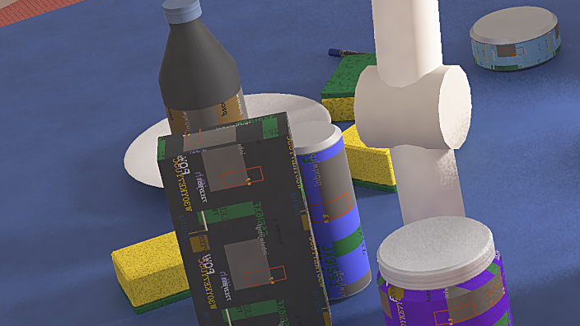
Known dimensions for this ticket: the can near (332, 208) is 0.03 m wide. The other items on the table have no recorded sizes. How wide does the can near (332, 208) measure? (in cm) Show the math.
Actual size ≈ 3.0 cm (as stated)
So the width is 3.0 cm.
